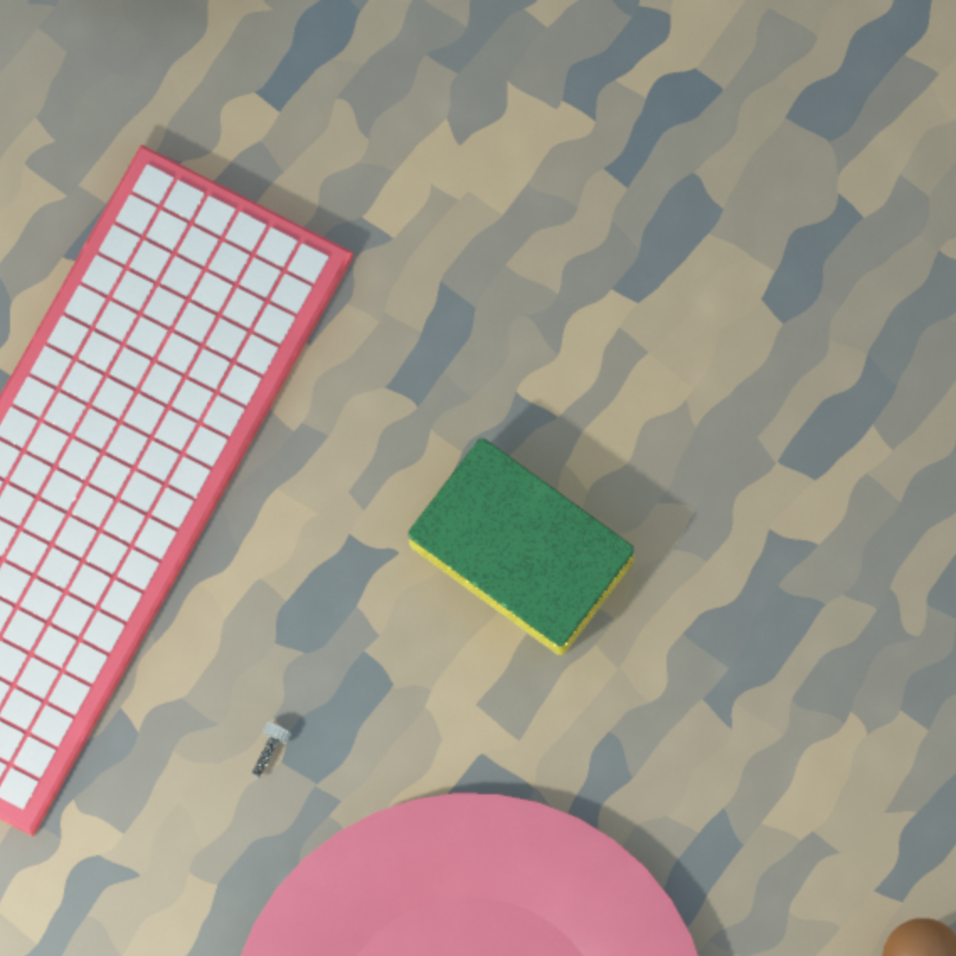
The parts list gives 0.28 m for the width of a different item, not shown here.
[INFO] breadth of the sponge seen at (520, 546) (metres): 0.07
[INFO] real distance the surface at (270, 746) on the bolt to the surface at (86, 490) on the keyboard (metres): 0.17
